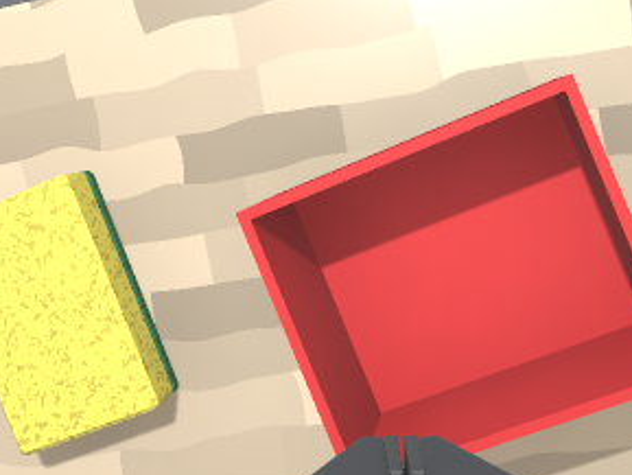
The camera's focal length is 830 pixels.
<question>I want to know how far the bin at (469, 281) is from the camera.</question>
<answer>33.6 centimetres</answer>
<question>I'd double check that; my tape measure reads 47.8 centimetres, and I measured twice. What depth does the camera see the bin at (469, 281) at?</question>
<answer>47.8 centimetres</answer>
